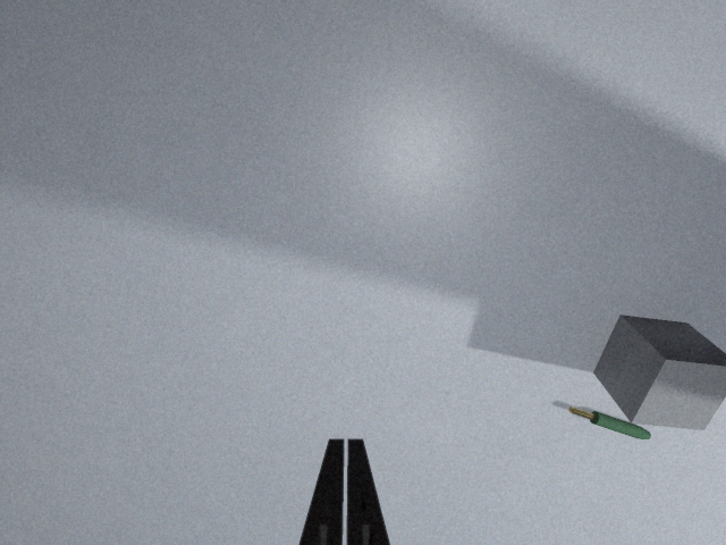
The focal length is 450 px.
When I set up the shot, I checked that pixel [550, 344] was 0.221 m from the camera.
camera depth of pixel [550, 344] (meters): 0.221
